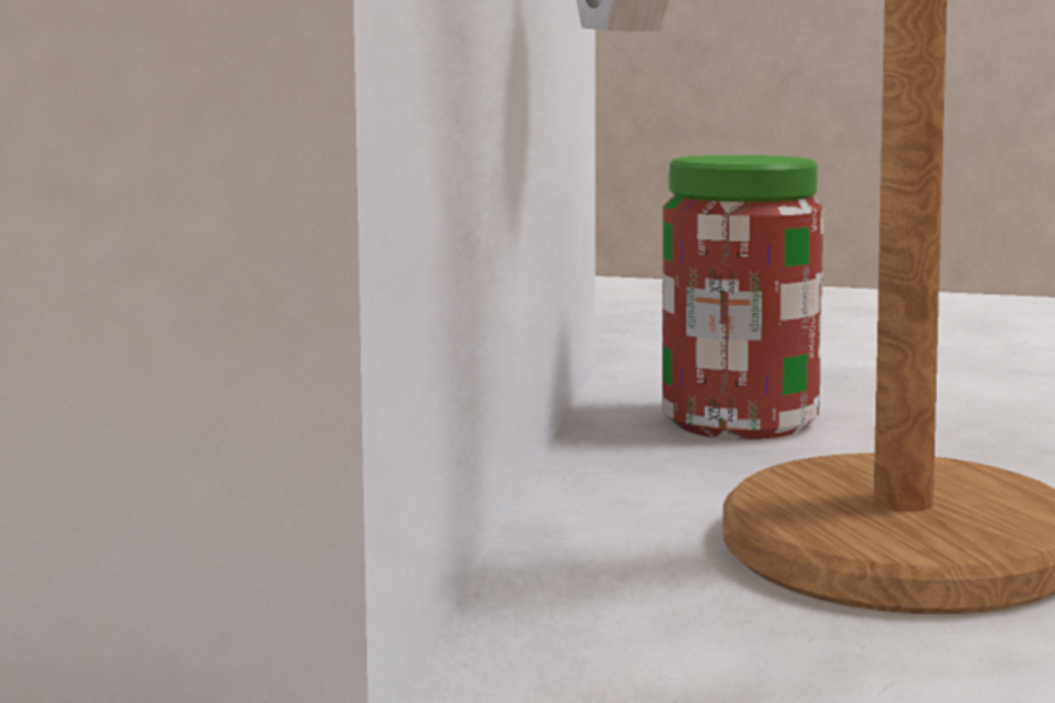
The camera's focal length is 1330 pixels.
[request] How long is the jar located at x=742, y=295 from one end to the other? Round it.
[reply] around 11 cm
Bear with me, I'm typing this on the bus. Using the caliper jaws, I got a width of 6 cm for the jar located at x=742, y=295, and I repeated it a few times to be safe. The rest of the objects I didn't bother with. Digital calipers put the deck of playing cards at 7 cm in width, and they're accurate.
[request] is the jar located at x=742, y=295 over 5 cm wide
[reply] yes
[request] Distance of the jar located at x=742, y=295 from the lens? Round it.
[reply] around 49 cm
